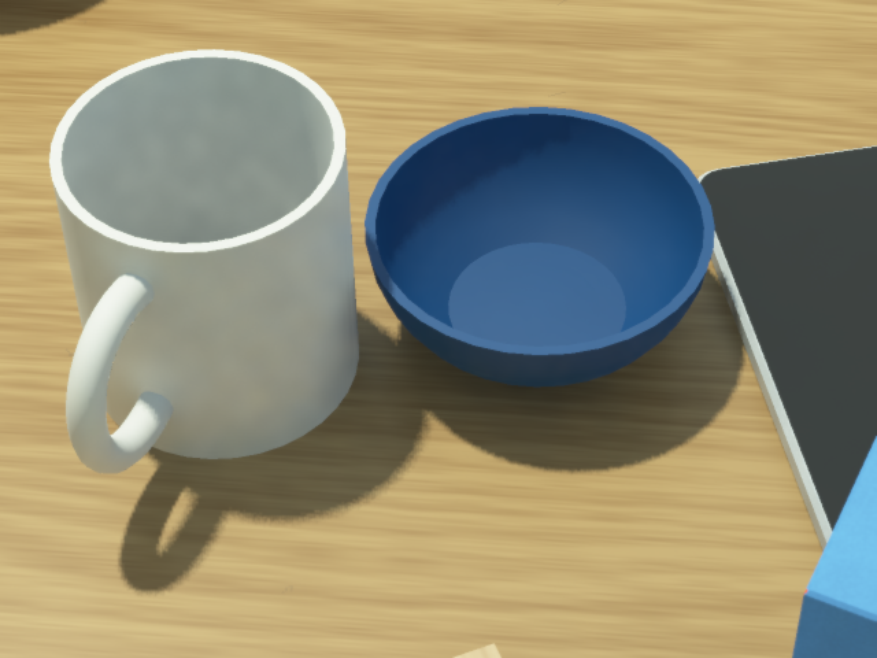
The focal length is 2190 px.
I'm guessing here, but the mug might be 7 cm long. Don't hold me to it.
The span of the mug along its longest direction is 11 cm.
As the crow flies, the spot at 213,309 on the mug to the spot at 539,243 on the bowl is 13 cm.
